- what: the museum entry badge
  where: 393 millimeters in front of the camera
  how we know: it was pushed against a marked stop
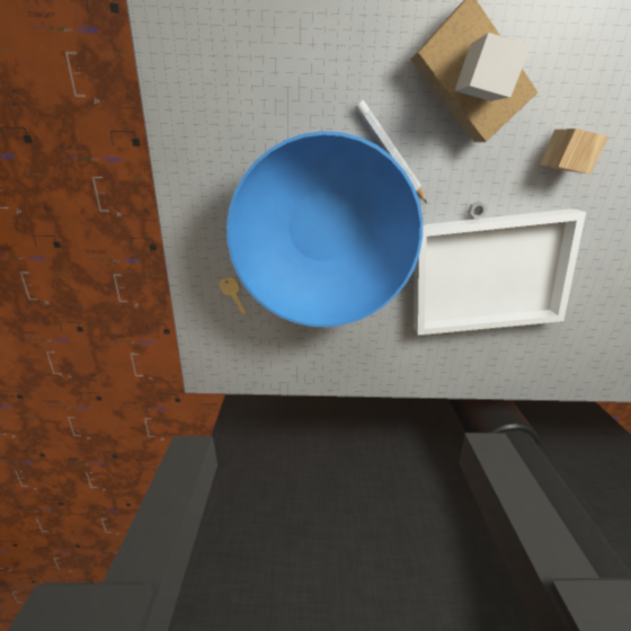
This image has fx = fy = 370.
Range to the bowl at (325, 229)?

Around 421 millimeters.

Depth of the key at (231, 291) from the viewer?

Roughly 454 millimeters.

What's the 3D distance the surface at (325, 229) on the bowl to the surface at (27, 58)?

1139 millimeters or so.

